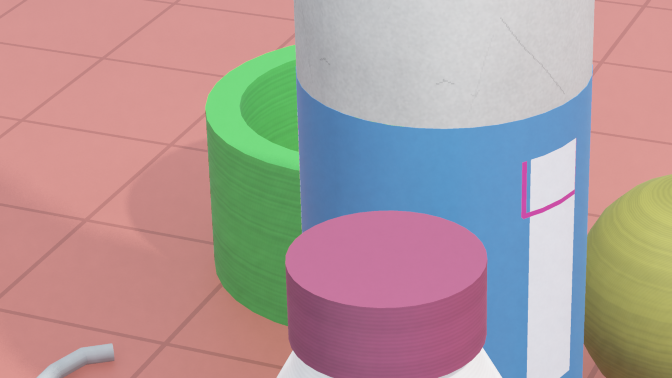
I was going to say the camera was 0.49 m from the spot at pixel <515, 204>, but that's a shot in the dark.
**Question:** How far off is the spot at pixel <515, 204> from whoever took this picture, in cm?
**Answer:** 39.6 centimetres

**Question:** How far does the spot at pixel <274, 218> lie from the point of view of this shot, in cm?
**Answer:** 53.4 centimetres

